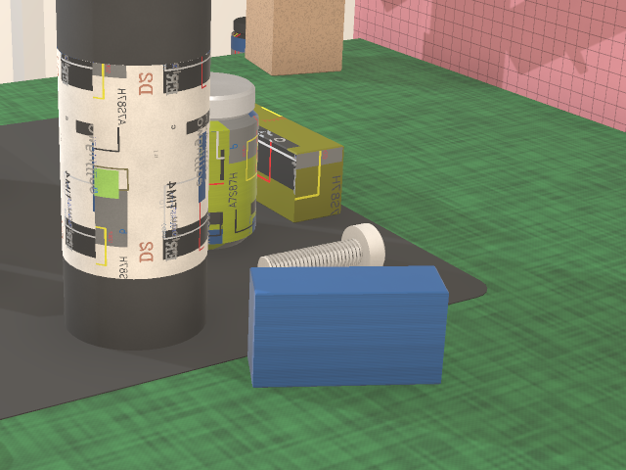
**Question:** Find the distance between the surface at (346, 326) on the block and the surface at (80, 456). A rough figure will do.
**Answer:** 14 centimeters

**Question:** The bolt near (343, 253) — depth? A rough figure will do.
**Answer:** 77 centimeters

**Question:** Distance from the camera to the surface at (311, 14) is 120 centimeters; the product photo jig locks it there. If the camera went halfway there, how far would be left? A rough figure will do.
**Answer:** 60 centimeters

